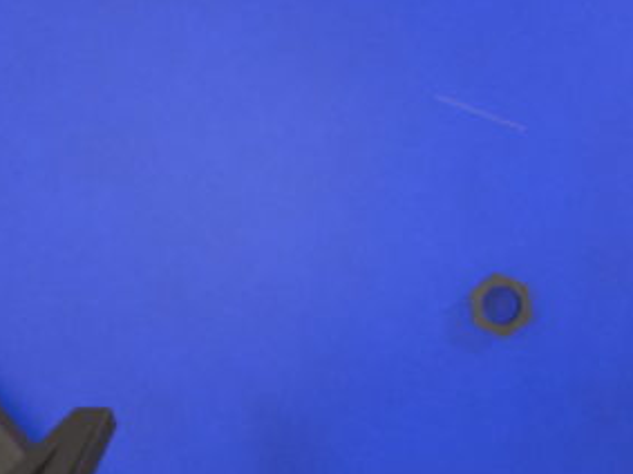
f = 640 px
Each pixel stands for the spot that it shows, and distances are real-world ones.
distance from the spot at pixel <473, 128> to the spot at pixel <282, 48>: 5 centimetres
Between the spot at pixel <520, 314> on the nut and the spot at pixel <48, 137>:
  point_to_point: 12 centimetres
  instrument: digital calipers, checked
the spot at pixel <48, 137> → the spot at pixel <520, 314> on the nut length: 12 centimetres
